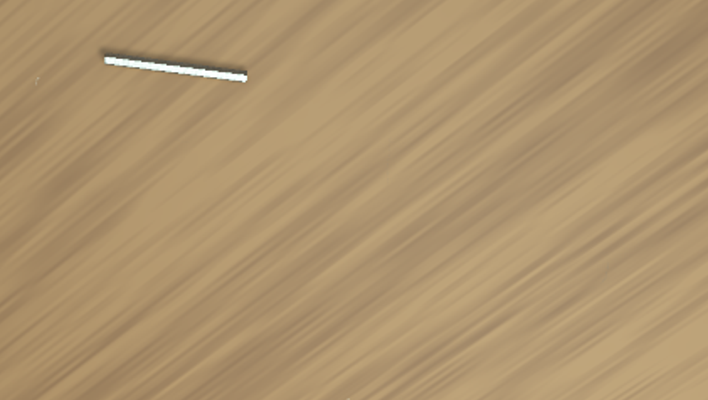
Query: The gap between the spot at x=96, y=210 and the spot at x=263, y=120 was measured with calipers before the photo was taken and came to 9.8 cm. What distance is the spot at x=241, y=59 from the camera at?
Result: The depth is 46.4 cm.
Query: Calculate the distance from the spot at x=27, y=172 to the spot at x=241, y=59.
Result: 12.2 cm
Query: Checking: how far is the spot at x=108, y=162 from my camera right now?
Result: It's 47.7 cm away.
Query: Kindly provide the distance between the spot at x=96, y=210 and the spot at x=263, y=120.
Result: It comes to 9.8 cm.
